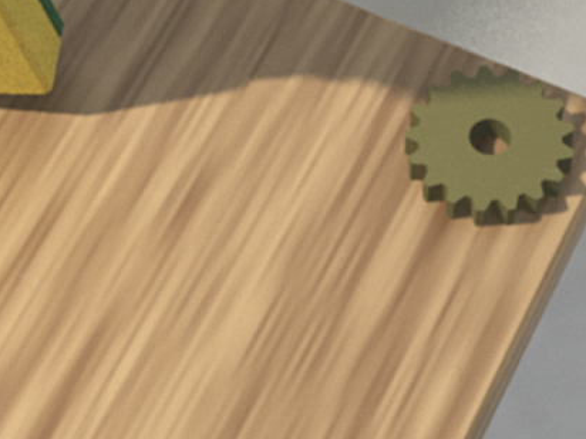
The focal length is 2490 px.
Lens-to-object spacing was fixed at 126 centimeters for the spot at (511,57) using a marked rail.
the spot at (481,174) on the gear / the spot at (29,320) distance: 12.6 centimeters
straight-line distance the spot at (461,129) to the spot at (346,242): 4.4 centimeters
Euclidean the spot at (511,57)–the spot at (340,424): 63.8 centimeters
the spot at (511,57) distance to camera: 126 centimeters
